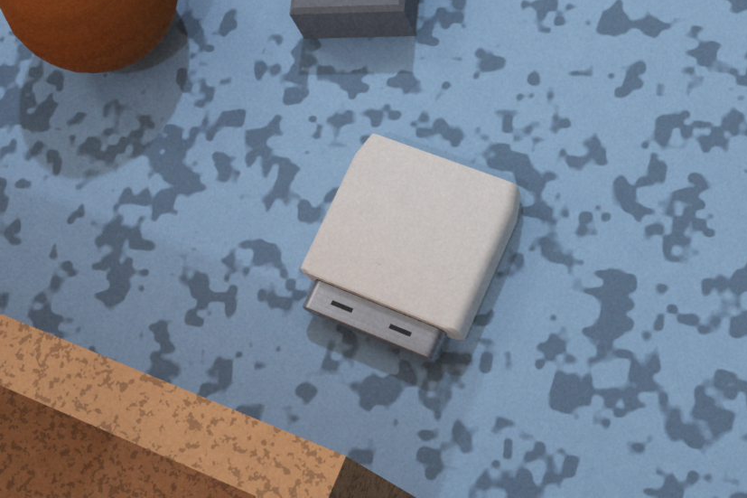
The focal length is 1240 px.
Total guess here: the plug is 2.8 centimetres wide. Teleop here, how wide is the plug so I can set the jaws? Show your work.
Distance from the camera ≈ 27.7 cm
Opposite edges: (328, 211), (489, 282)
Apparent span = √((489 - 328)² + (282 - 211)²) = 176 px
Actual span = distance from the camera × apparent span / focal length = 27.7 × 176 / 1240 = 3.9 cm
